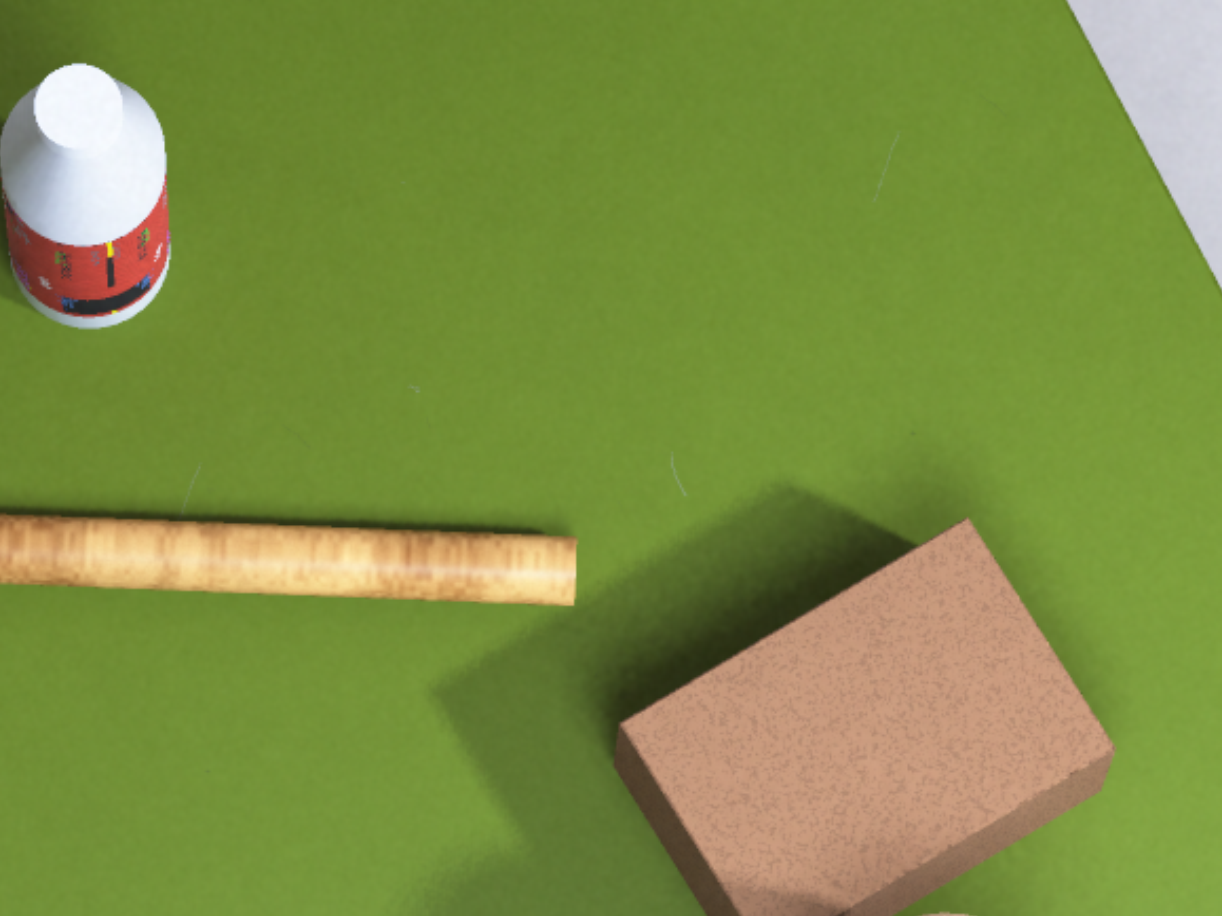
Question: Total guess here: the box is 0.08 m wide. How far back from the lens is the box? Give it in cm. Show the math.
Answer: Physical span: about 10.6 cm
Endpoints: (785, 626), (940, 884)
Span in the image = sqrt((940 - 785)^2 + (884 - 626)^2) = 301 px
Focal length: about 9560 px
Distance from the camera = focal length * physical span / span in the image = 9560 * 10.6 / 301 = 336.7 cm
